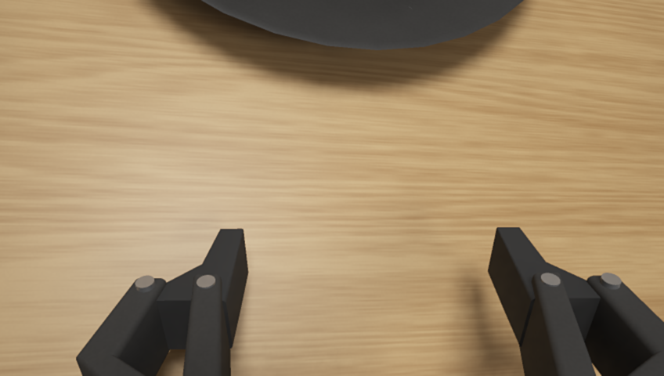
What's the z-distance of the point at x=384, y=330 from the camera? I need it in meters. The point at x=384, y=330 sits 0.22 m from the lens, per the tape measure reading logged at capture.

0.22m

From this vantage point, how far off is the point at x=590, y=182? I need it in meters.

0.271m

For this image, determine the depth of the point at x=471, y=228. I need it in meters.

0.246m

